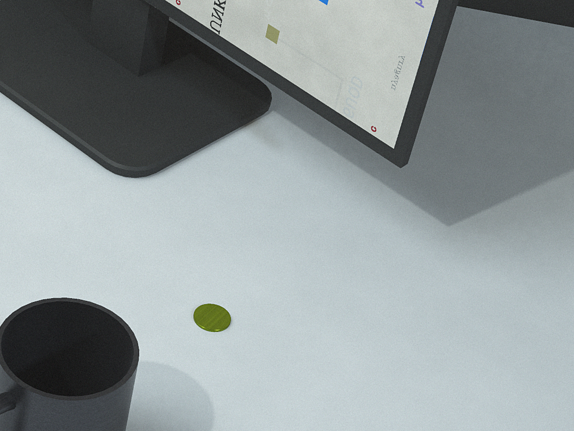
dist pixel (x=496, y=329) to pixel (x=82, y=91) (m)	0.353
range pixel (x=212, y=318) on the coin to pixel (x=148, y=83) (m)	0.243
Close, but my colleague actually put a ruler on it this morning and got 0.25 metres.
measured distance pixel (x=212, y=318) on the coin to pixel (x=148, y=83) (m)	0.25
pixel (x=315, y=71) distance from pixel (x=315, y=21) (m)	0.038
